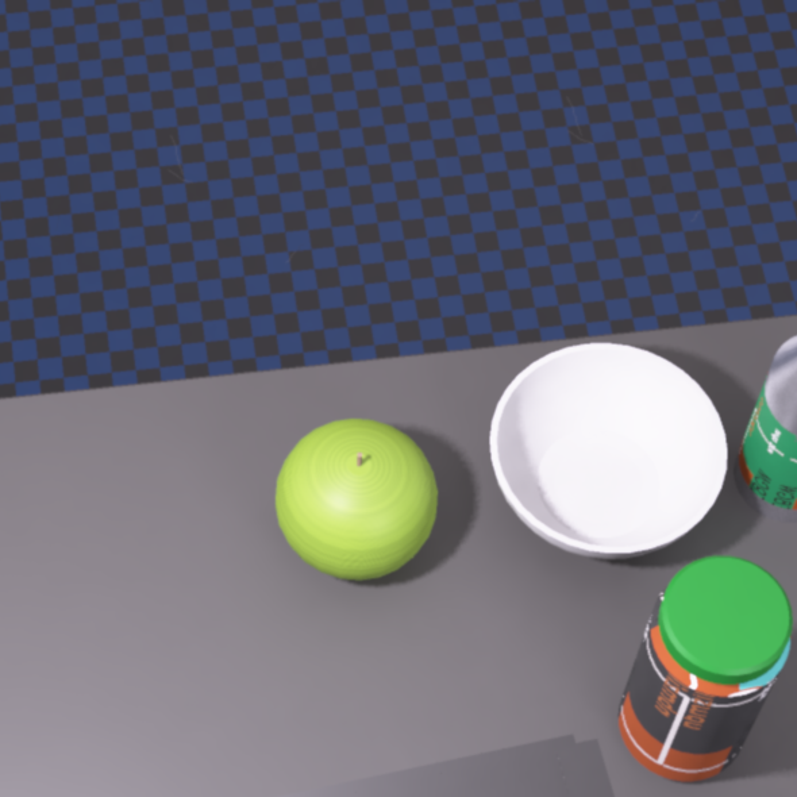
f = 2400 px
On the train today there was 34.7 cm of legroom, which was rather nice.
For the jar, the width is 6 cm.
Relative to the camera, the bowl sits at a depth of 123.3 cm.
